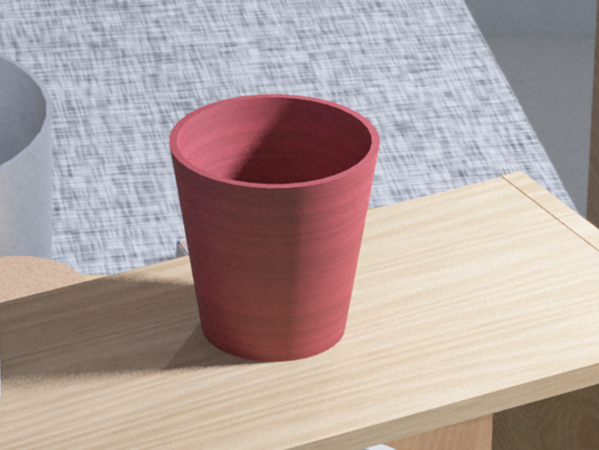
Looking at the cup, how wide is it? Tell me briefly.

Probably around 0.07 meters.

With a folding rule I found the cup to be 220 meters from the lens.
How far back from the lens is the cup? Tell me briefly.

That 220 meters doesn't fit this picture. I'd estimate 1.4 meters.

